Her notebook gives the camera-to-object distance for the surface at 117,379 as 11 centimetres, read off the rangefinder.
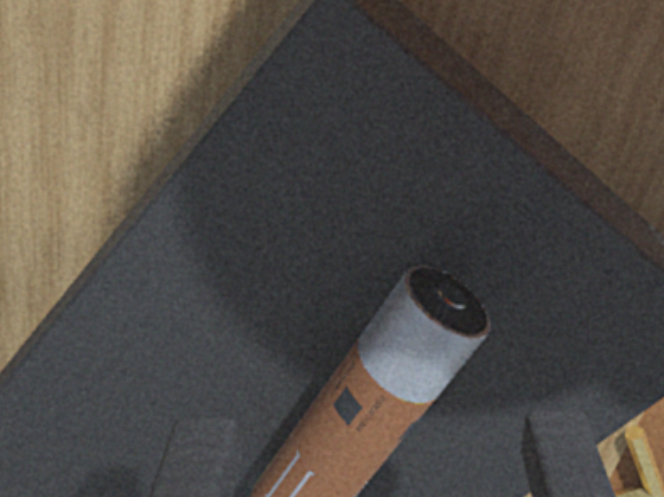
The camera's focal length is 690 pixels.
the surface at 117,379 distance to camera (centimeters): 11
